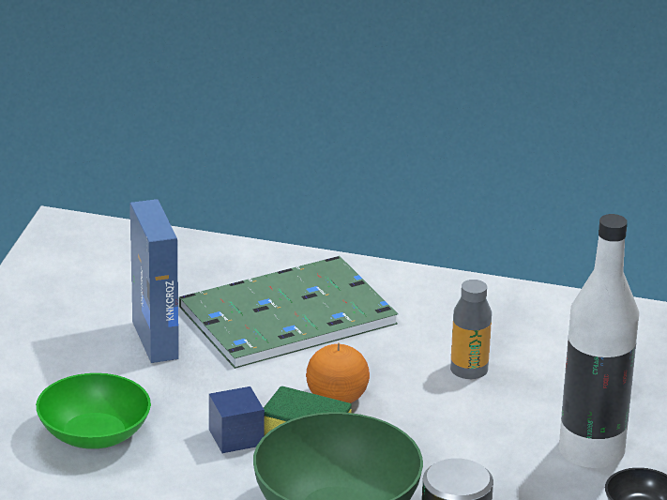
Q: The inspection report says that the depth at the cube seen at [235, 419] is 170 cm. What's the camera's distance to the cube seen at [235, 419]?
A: 170 cm
